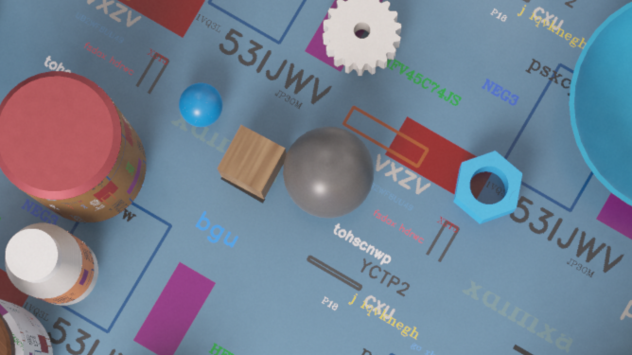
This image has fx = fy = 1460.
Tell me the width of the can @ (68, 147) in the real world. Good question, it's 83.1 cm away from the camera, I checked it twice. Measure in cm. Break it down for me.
Depth ≈ 83.1 cm, as given
Edges: (21, 189), (117, 107)
Apparent size = sqrt((117 - 21)^2 + (189 - 107)^2) = 126 px
True size = depth * apparent size / focal length = 83.1 * 126 / 1460 = 7.2 cm
